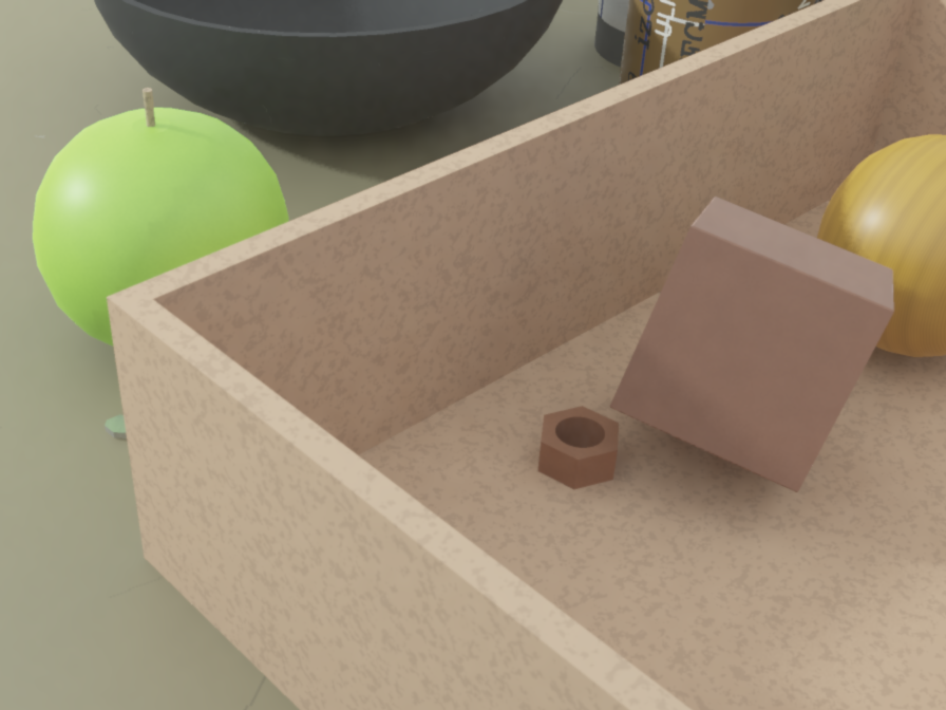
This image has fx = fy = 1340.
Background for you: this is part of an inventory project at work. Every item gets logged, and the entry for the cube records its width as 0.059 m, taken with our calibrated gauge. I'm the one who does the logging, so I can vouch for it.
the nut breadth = 0.024 m
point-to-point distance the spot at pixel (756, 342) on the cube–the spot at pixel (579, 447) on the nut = 0.076 m
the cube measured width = 0.059 m
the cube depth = 0.381 m
